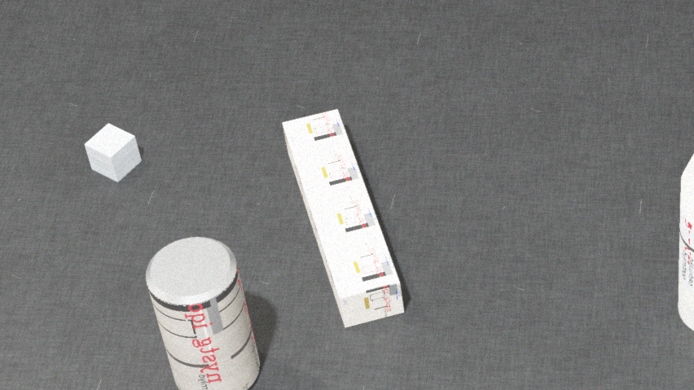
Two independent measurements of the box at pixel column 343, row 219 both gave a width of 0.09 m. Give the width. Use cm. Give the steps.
Actual size = 9.0 cm (from the question)
Answer: 9.0 cm
